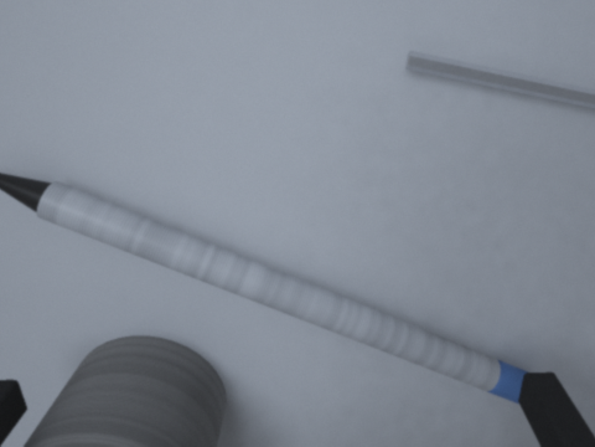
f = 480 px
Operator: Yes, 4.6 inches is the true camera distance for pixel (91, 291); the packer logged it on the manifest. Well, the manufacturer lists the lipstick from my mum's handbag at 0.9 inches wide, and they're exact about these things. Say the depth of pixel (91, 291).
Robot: 4.6 inches
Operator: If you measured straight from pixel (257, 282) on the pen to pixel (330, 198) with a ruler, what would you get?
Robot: 0.9 inches
